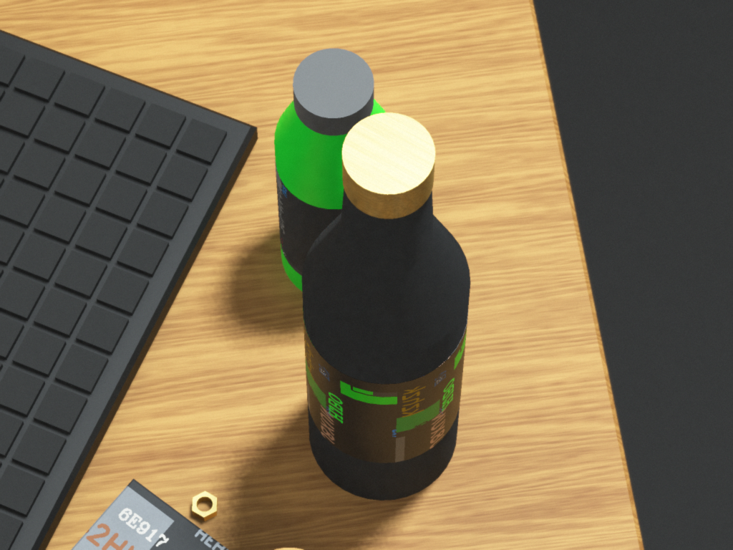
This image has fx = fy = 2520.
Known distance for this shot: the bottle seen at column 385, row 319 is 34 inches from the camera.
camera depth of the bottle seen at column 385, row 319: 34 inches
